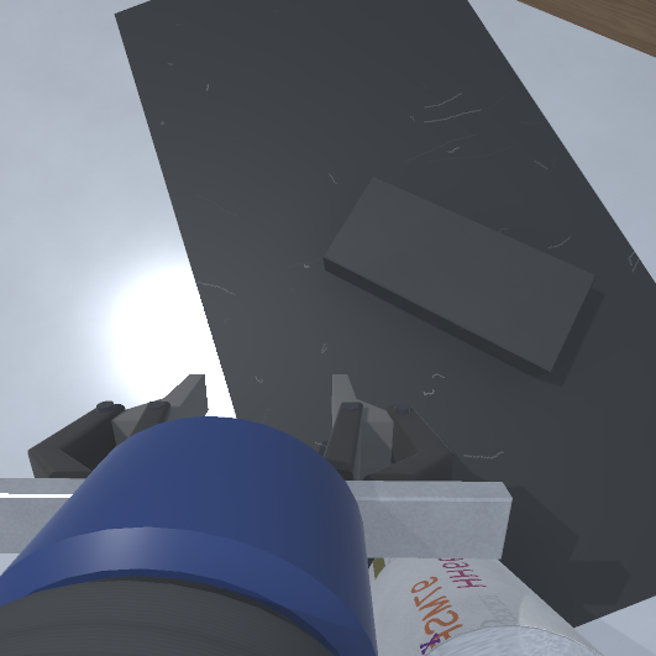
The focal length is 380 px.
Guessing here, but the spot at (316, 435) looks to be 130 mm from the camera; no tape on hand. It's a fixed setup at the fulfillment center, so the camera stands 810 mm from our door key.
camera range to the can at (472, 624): 98 mm
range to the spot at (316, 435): 212 mm
